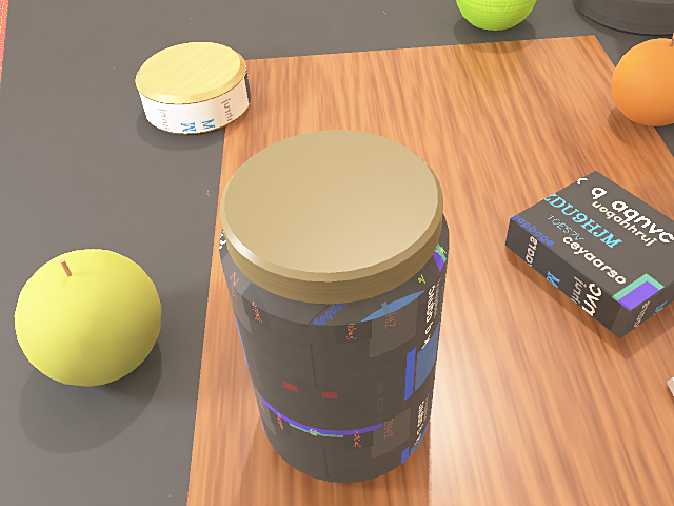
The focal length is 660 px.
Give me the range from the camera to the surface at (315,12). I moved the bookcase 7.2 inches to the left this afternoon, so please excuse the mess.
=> 24.9 inches.
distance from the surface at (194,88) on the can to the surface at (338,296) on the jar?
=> 12.7 inches.
